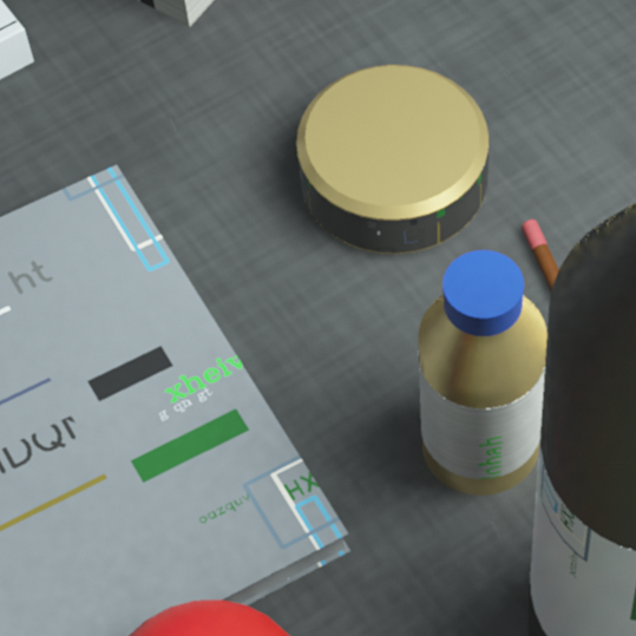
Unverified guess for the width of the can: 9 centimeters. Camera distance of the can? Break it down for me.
Physical span ≈ 8.3 cm
Edge pixels: (299, 159), (487, 159)
Span in pixels = 487 - 299 = 188 px
Focal length ≈ 2030 px
Distance from the camera = focal length * physical span / span in pixels = 2030 * 8.3 / 188 = 89.6 cm
